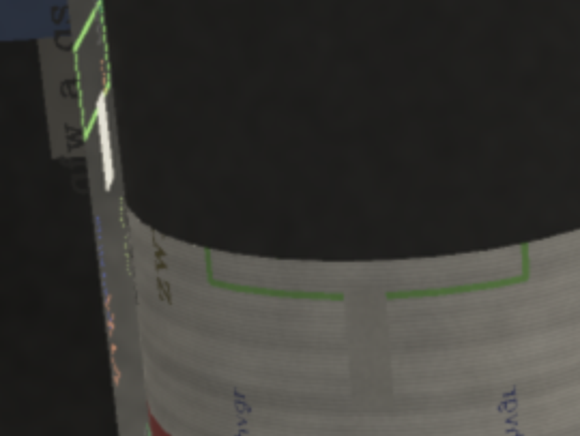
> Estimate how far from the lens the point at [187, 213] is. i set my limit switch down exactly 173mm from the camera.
281mm.
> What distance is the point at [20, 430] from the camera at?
395mm.
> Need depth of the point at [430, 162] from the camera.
267mm.
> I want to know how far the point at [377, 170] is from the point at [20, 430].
147mm.
